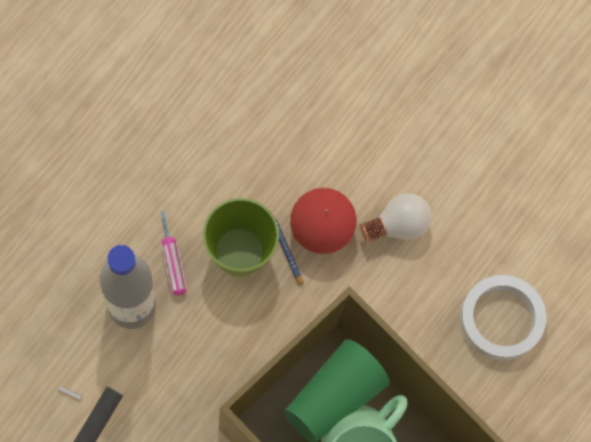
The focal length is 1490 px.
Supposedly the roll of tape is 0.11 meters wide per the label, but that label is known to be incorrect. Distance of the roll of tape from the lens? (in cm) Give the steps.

Actual span ≈ 10.6 cm
Edge pixels: (472, 347), (532, 288)
Apparent span = √((532 - 472)² + (347 - 288)²) = 84 px
Distance from the camera = focal length · actual span / apparent span = 1490 · 10.6 / 84 = 188.0 cm
